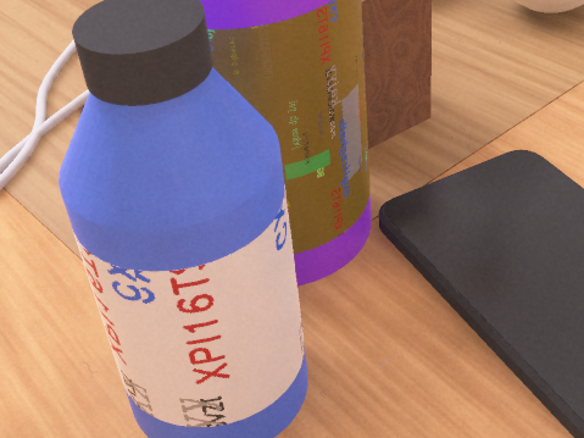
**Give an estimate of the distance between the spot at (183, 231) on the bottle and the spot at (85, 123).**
35 millimetres

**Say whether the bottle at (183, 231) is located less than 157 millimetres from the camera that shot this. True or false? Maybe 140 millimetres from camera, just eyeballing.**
false

